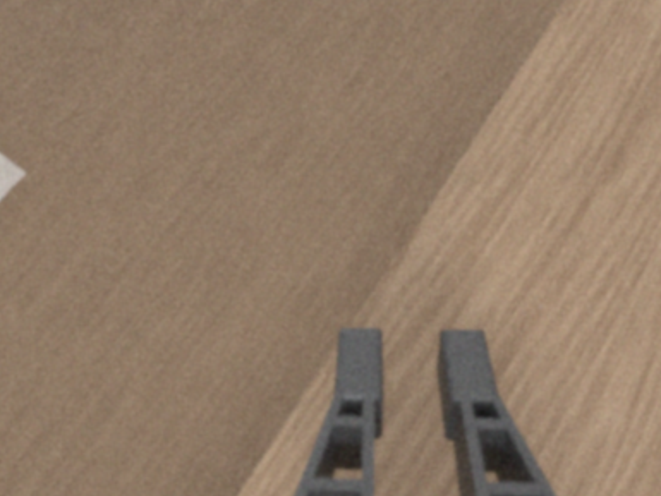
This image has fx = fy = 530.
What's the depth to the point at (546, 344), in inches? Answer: 9.6
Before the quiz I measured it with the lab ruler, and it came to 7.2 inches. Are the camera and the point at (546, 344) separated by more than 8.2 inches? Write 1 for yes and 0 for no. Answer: 0
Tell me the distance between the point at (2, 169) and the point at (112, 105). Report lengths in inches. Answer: 12
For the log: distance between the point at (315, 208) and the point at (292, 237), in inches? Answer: 2.9
